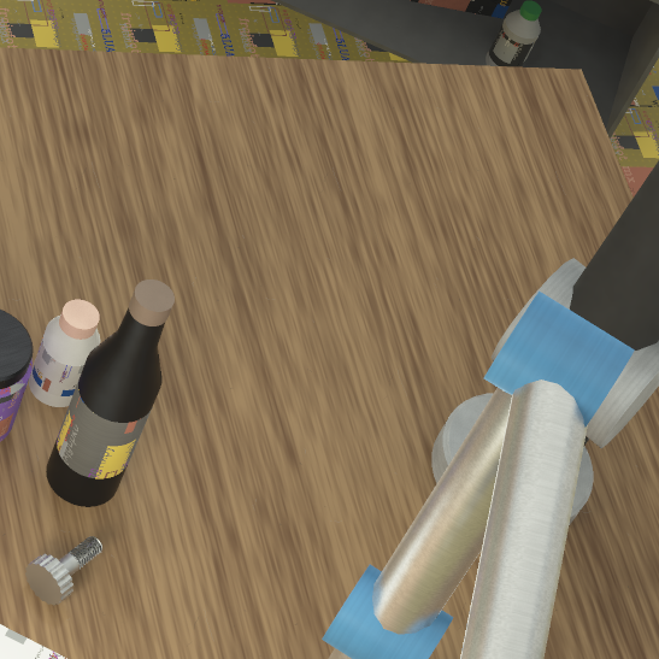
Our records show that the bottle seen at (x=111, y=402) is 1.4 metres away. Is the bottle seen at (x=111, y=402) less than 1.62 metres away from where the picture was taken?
yes
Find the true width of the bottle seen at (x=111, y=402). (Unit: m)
0.05 metres
